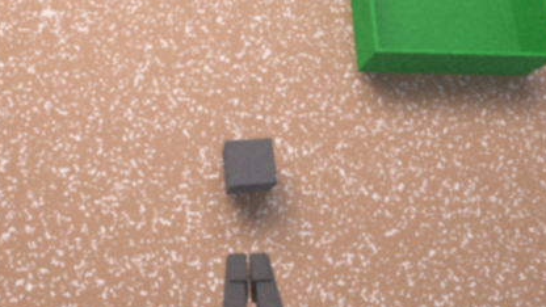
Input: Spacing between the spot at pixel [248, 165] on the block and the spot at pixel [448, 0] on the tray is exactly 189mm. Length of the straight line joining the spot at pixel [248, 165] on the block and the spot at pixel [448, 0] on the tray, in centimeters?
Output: 18.9 centimeters
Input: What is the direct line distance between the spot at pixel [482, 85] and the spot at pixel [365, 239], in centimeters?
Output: 13.2 centimeters
